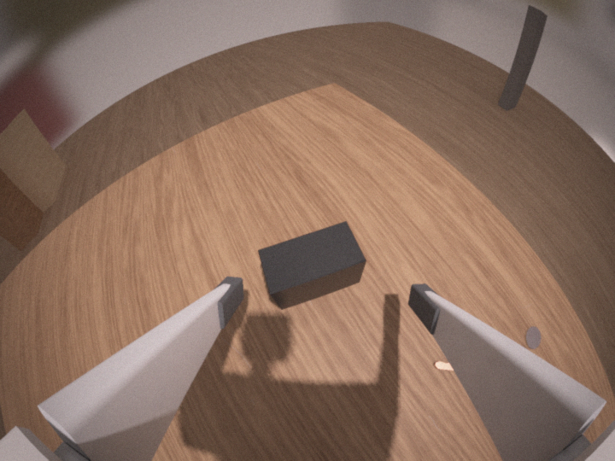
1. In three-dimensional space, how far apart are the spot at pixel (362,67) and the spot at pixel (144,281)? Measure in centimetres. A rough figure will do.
I'd say 284 centimetres.
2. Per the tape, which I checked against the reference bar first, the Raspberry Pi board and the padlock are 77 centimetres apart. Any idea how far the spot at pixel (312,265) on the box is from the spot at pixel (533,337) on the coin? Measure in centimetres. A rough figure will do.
Approximately 21 centimetres.
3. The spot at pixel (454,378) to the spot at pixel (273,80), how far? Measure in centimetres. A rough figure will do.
Around 262 centimetres, point to point.
